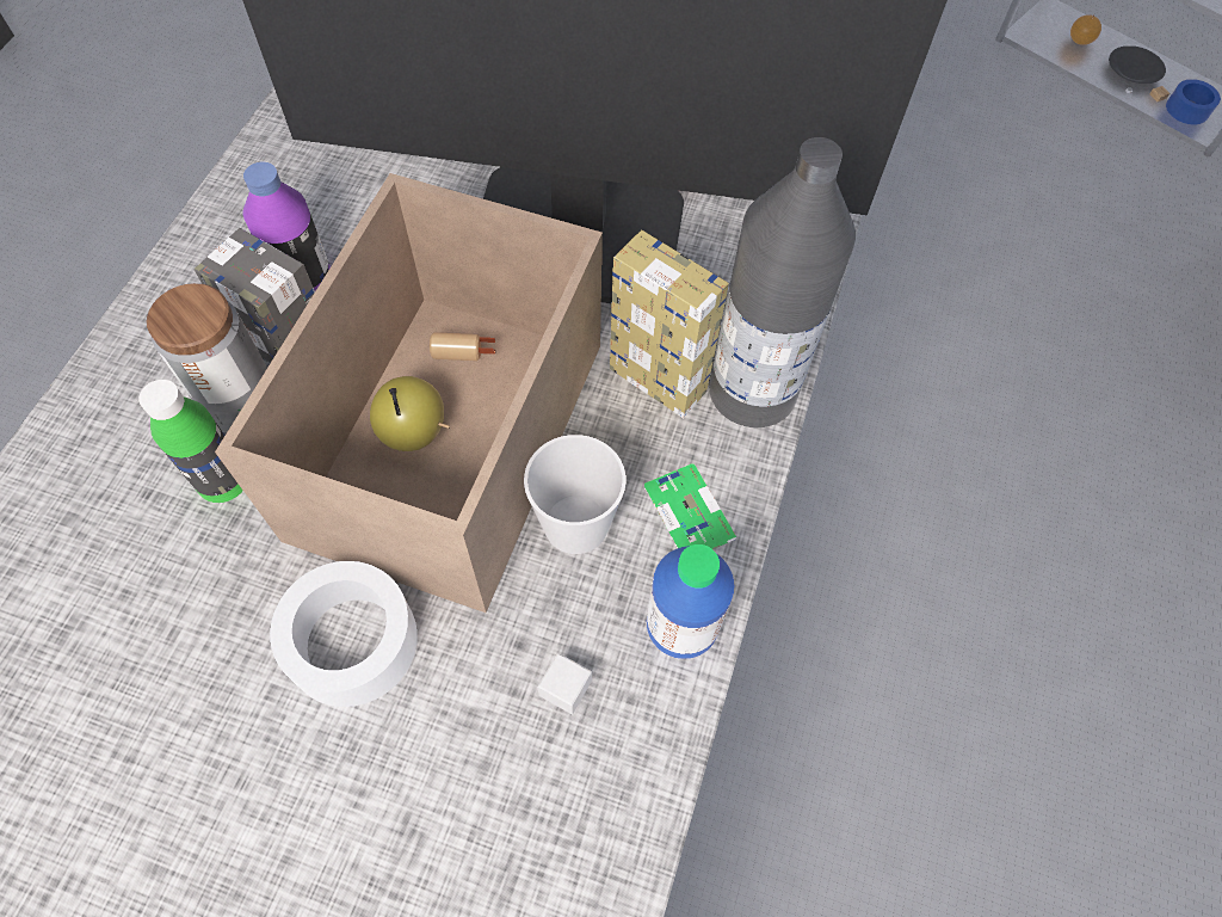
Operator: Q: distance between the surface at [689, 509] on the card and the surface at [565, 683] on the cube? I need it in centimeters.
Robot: 20.6 centimeters.
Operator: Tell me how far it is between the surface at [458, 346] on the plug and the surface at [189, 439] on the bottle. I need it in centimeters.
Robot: 26.4 centimeters.
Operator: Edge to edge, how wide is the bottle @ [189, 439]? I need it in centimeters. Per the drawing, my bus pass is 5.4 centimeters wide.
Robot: 4.7 centimeters.
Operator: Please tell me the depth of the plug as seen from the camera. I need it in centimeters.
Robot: 91.8 centimeters.
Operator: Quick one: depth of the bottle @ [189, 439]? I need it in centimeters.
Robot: 77.2 centimeters.
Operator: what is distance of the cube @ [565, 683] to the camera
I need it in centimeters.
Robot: 75.9 centimeters.
